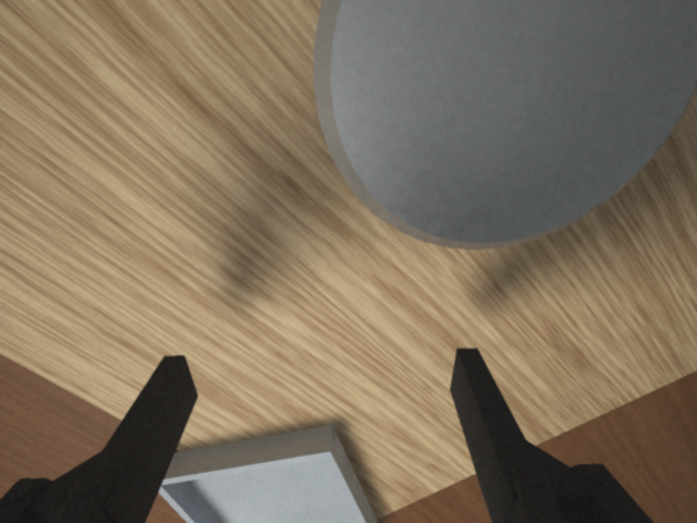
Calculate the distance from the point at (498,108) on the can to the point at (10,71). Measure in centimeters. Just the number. 13.9
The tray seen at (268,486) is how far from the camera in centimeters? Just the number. 20.8
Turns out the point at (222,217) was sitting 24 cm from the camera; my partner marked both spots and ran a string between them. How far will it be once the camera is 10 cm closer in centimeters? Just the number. 14
